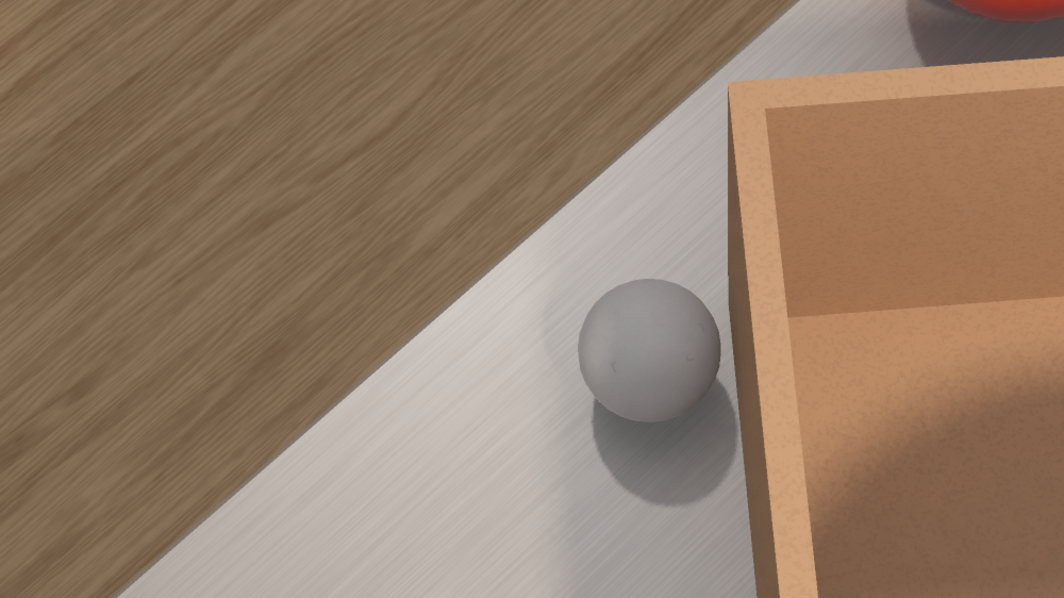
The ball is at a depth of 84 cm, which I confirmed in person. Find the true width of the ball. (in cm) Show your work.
Distance ≈ 84.0 cm (as stated)
Edge pixels: (578, 350), (720, 350)
Size in the image = 720 - 578 = 142 px
Focal length ≈ 2600 px
Actual size = distance * size in the image / focal length = 84.0 * 142 / 2600 = 4.6 cm
